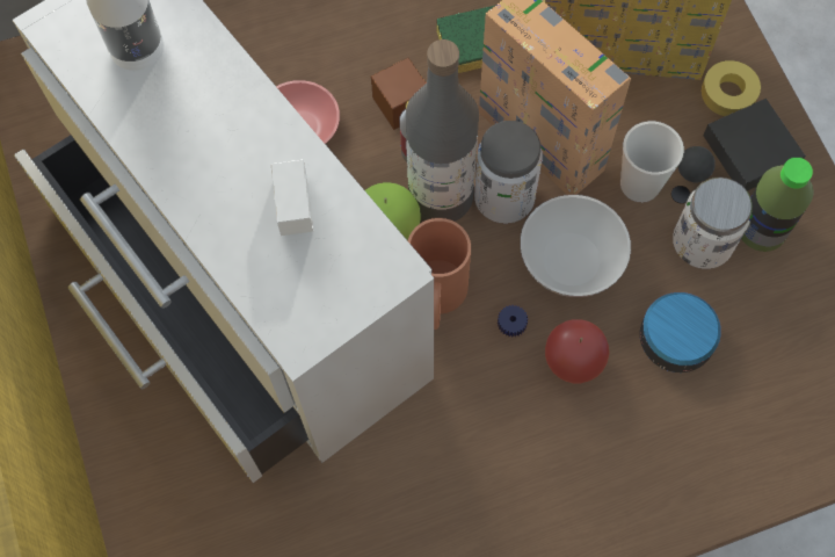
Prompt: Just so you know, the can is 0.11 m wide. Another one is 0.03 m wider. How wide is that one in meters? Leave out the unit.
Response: 0.14

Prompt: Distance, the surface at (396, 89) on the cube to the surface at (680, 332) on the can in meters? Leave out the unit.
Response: 0.57

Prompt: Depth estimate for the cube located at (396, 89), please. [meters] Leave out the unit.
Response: 1.85

